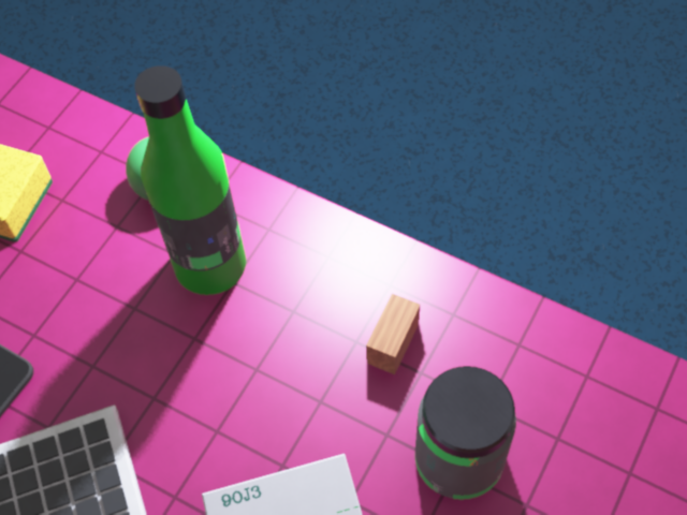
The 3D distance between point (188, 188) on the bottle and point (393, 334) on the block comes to 193 millimetres.
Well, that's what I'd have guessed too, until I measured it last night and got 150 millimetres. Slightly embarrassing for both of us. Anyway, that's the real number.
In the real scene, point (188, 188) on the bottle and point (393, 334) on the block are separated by 150 millimetres, point to point.
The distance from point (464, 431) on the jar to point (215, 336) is 189 millimetres.
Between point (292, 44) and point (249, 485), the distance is 1217 millimetres.
